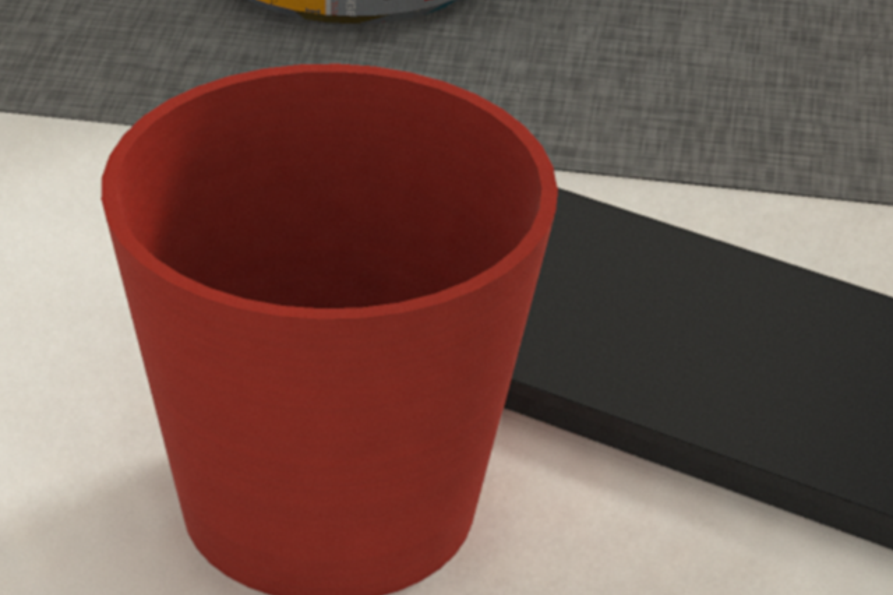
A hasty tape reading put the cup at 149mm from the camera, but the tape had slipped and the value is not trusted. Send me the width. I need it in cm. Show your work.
Depth ≈ 49.9 cm
Edges: (146, 377), (538, 275)
Span in pixels = √((538 - 146)² + (377 - 275)²) = 405 px
Focal length ≈ 2670 px
Physical span = depth · span in pixels / focal length = 49.9 · 405 / 2670 = 7.6 cm
